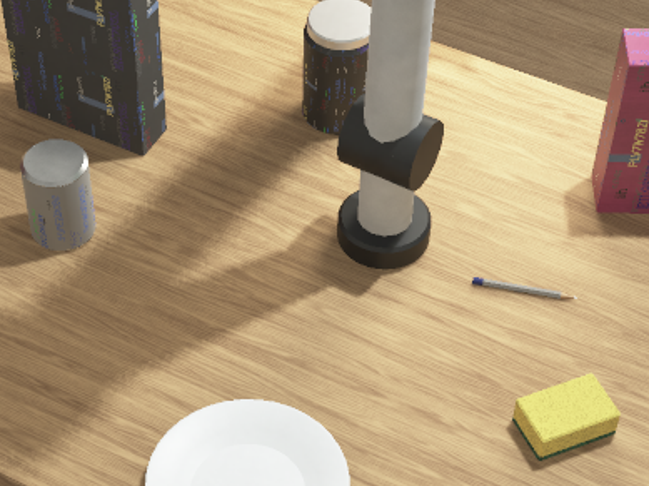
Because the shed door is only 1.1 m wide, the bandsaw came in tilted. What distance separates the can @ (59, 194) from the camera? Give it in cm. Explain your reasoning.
Real size ≈ 7.1 cm
Edges: (26, 199), (90, 190)
Size in the image = √((90 − 26)² + (199 − 190)²) = 65 px
Focal length ≈ 1610 px
Distance = focal length × real size / size in the image = 1610 × 7.1 / 65 = 175.9 cm
